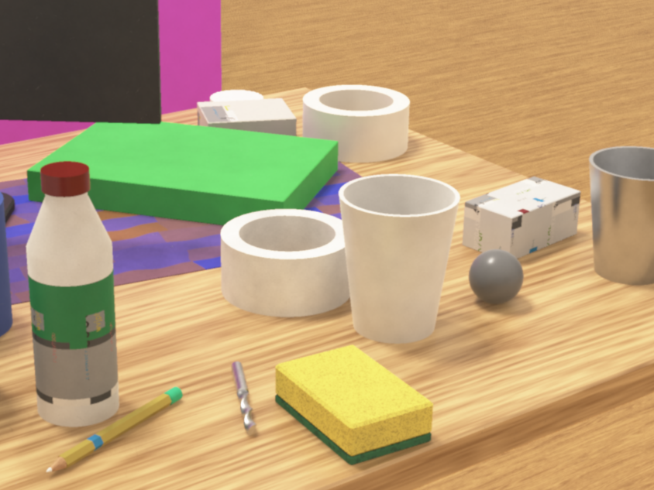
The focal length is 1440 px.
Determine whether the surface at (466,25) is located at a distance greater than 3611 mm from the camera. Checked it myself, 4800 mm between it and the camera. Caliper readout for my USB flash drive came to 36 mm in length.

Yes

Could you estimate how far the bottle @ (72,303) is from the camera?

837 mm from the camera.

